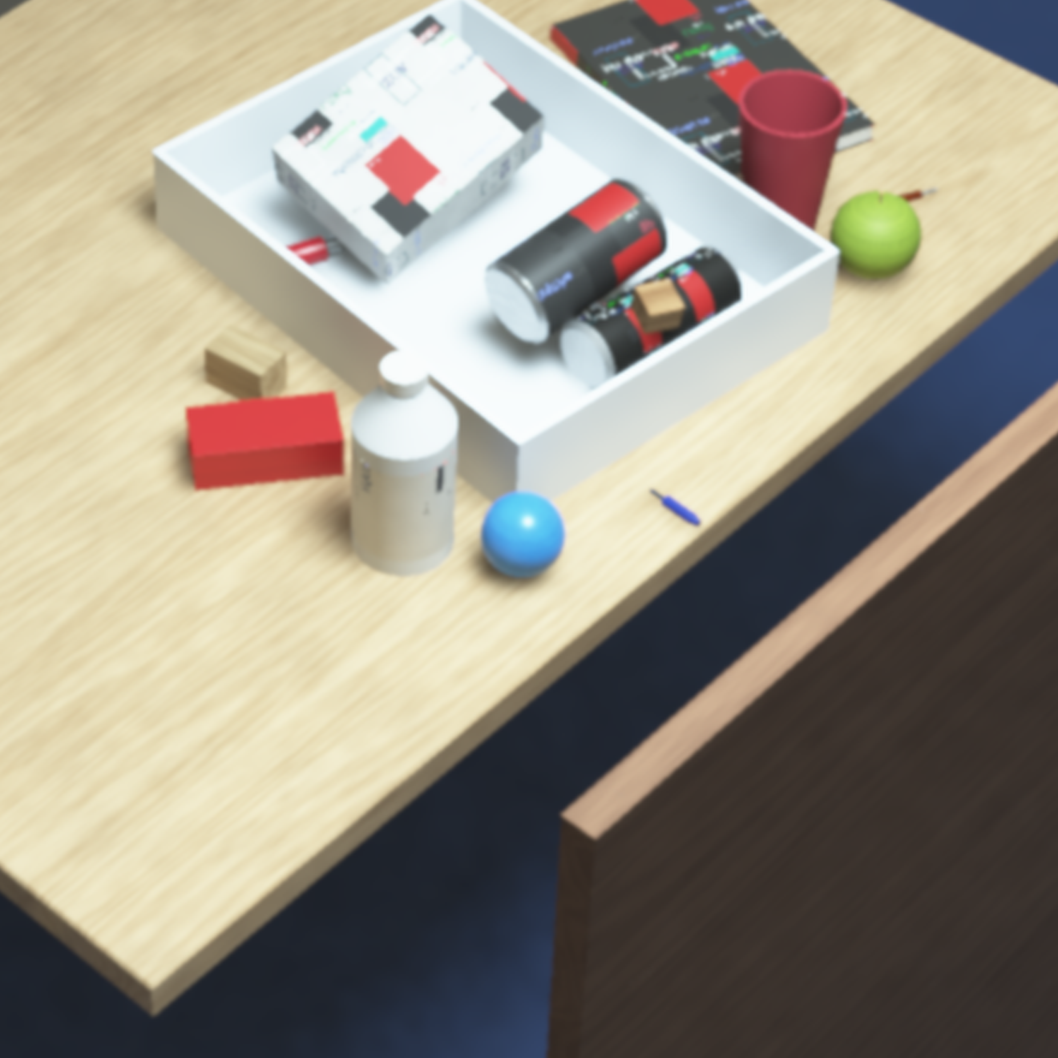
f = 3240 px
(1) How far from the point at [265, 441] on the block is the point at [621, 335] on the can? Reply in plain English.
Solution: Close to 0.26 meters.
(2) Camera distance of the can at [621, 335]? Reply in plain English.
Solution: It's roughly 2.25 meters from the lens.
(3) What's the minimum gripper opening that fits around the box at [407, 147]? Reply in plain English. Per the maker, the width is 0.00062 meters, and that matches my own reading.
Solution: I think there's been a mix-up: it looks like 0.17 meters, not 0.00062 meters.
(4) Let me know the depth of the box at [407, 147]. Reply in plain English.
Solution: I'd estimate 2.34 meters.
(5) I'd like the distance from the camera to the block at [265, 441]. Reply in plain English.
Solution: Close to 2.21 meters.
